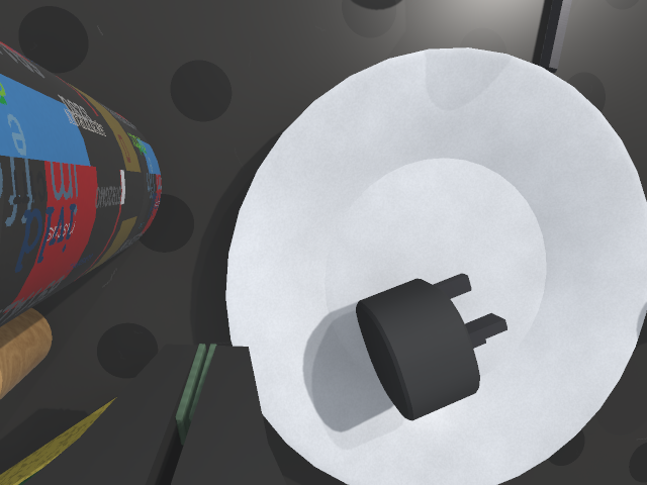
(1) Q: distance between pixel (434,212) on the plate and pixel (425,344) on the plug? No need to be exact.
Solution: 6 cm
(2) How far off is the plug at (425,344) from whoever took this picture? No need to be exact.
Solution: 14 cm
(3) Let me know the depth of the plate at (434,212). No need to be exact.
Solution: 18 cm
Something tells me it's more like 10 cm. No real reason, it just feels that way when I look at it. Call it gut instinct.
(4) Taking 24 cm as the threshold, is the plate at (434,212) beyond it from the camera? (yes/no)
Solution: No
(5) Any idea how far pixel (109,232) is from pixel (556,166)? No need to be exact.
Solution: 16 cm
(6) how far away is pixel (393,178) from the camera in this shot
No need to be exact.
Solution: 18 cm
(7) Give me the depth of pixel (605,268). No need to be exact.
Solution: 19 cm
